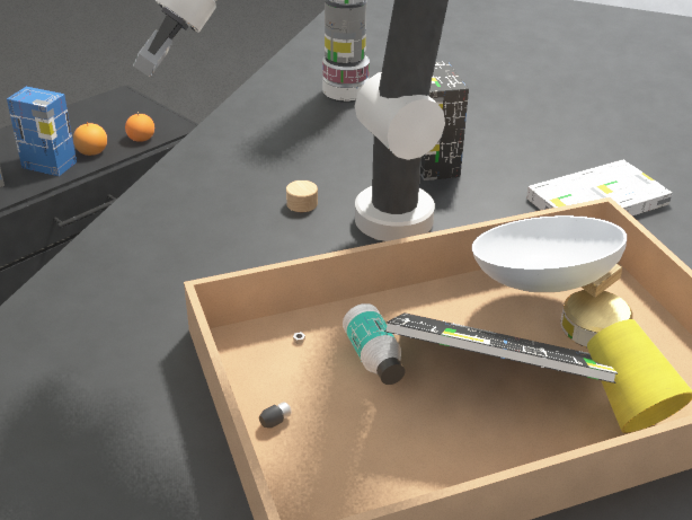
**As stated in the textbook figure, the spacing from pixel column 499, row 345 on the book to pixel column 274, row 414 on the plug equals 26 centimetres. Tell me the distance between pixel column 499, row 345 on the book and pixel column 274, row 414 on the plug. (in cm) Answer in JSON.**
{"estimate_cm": 26}

